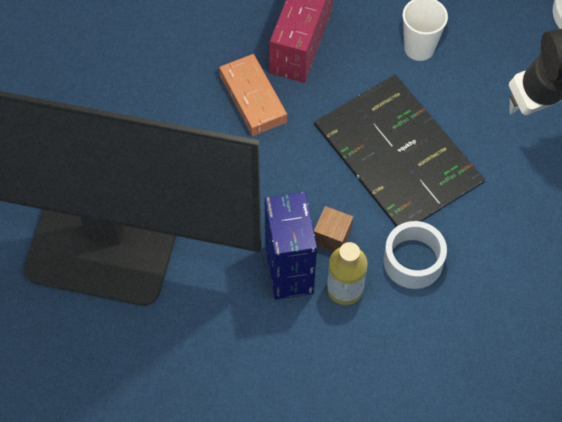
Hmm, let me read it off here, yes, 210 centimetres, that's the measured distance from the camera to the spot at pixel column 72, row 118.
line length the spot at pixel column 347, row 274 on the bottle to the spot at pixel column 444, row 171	37 centimetres.
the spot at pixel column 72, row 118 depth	210 centimetres.
